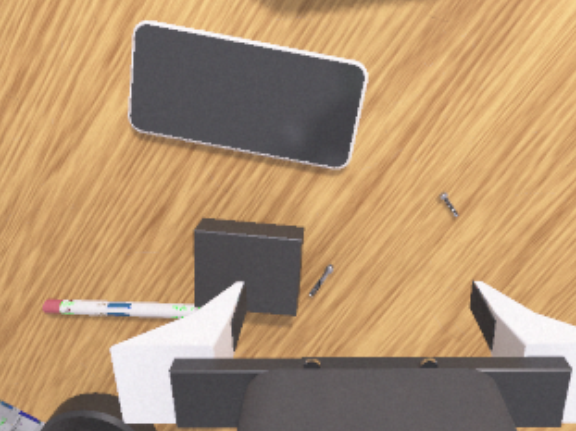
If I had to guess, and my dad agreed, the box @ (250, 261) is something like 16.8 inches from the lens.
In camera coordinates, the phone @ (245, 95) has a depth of 10.6 inches.
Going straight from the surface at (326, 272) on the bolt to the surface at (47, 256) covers 7.9 inches.
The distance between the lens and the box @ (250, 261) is 11.9 inches.
